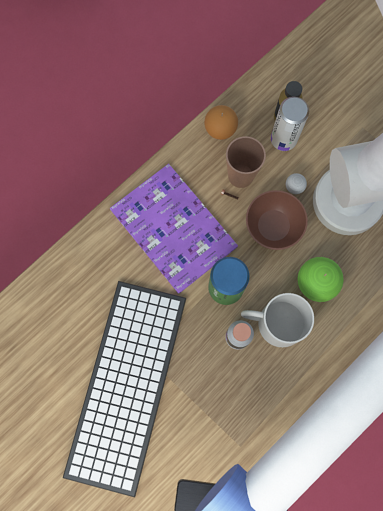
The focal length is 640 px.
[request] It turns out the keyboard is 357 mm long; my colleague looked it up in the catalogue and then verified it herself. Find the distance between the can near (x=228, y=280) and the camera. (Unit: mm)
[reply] Depth: 1074 mm.
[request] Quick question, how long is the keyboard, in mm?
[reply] 357 mm.
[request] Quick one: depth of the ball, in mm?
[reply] That's 1200 mm.
